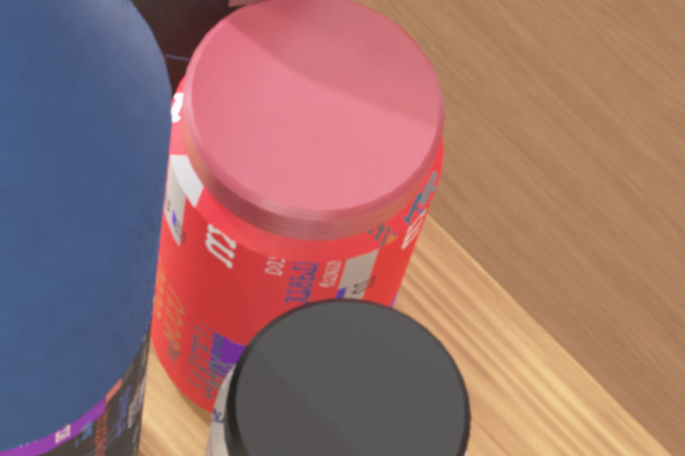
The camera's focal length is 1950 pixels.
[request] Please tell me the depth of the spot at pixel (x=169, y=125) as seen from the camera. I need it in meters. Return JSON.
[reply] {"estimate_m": 0.384}
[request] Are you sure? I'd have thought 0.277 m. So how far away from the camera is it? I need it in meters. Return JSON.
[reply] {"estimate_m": 0.384}
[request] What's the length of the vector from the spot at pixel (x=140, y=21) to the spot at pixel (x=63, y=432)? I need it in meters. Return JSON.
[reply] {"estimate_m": 0.102}
